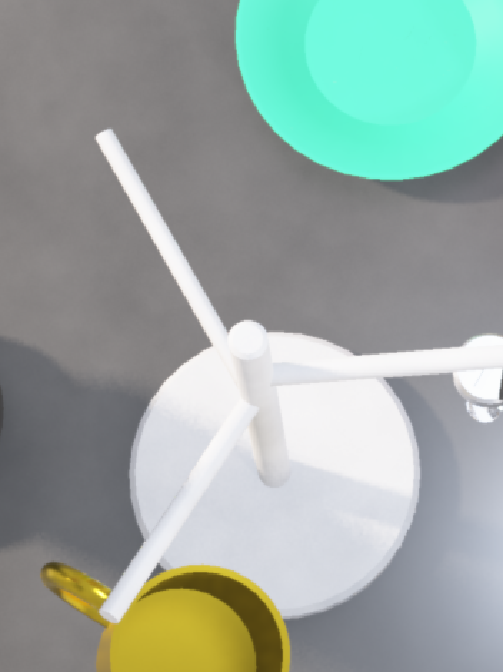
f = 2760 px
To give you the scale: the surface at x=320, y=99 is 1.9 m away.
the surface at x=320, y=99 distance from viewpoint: 1.9 m
